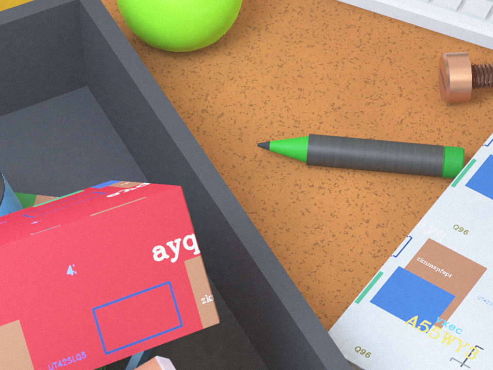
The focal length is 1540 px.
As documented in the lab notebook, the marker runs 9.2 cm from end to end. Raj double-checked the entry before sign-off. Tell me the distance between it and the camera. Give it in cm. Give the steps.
Physical size = 9.2 cm (from the question)
Opposite edges: (257, 144), (463, 163)
Apparent size = √((463 - 257)² + (163 - 144)²) = 207 px
Depth = focal length · physical size / apparent size = 1540 · 9.2 / 207 = 68.4 cm
